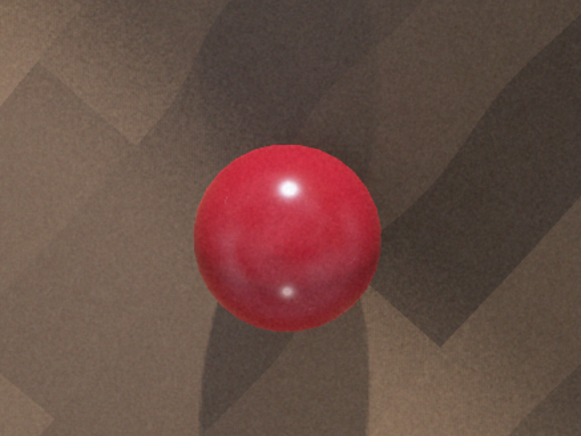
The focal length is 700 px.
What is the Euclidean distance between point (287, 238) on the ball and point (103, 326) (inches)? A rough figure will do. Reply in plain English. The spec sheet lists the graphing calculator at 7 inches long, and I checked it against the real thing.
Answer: Around 5 inches.
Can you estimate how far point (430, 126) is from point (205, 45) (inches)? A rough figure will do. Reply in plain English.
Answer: About 4 inches, straight-line.
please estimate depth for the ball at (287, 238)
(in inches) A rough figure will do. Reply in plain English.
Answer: The depth is 9 inches.
